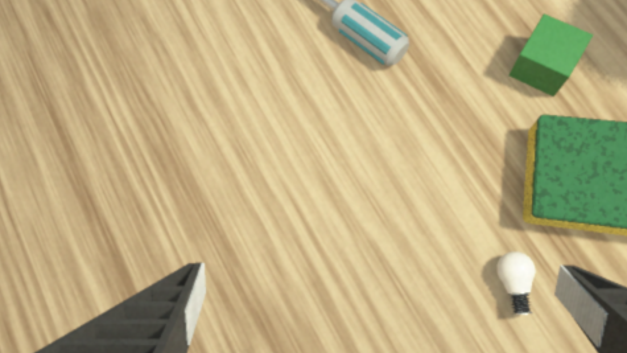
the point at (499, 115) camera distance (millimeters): 346
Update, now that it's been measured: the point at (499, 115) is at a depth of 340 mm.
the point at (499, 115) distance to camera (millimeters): 340
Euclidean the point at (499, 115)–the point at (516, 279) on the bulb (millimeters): 105
